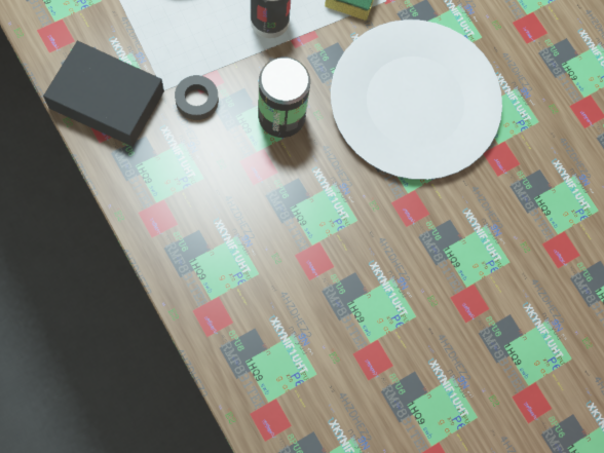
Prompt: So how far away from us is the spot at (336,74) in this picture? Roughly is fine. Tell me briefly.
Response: Estimated at 1.4 meters.

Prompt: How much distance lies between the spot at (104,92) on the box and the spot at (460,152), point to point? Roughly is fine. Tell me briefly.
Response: roughly 0.5 meters

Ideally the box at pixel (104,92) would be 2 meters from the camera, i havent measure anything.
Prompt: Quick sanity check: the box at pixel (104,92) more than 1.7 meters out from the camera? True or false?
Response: False.

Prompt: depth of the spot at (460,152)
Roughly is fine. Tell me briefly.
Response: Estimated at 1.4 meters.

